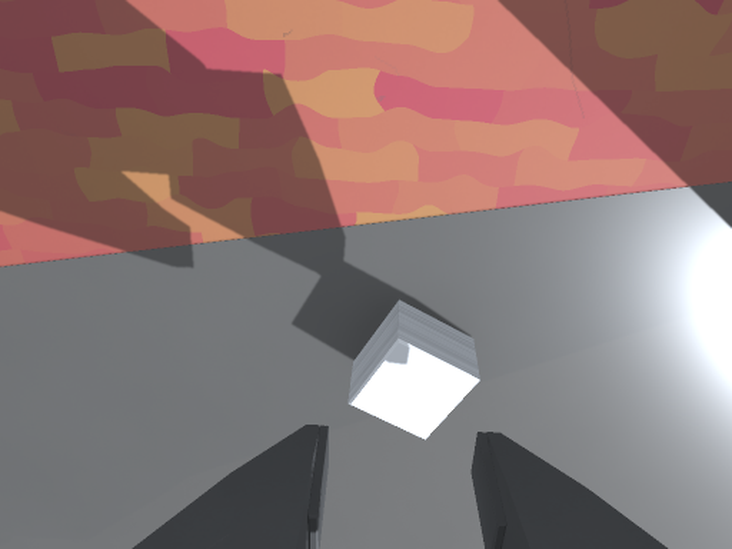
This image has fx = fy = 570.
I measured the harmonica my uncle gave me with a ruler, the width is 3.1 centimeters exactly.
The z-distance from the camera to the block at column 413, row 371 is 16.8 centimeters.
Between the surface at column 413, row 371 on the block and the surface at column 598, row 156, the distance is 7.9 centimeters.
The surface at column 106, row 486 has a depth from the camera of 23.8 centimeters.
